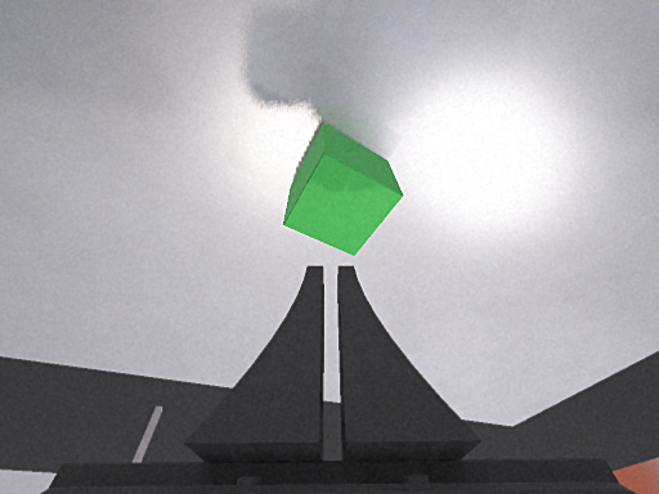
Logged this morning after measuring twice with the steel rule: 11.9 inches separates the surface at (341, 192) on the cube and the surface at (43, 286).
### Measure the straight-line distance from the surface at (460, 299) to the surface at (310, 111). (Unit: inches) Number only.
8.9

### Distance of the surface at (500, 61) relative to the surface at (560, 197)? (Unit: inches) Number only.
4.6

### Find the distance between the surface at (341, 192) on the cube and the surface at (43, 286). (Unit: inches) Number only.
11.9

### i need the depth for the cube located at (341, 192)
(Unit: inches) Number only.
6

